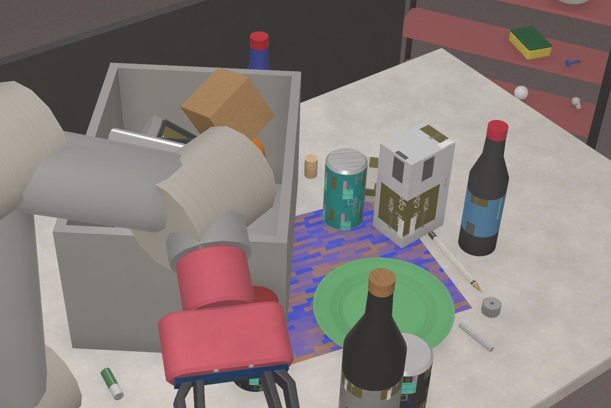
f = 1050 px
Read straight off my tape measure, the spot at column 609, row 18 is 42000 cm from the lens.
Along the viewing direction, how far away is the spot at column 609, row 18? It looks closer to 267.7 cm, so I'd double-check that 42000 cm.
